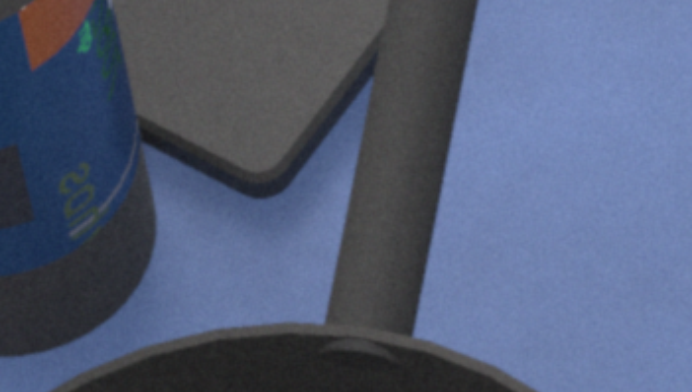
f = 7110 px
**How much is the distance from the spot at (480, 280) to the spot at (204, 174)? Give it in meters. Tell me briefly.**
It comes to 0.08 meters.

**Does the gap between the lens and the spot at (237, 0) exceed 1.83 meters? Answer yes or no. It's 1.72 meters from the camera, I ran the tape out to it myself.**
No.

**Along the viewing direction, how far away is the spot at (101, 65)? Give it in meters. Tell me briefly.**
Depth: 1.62 meters.

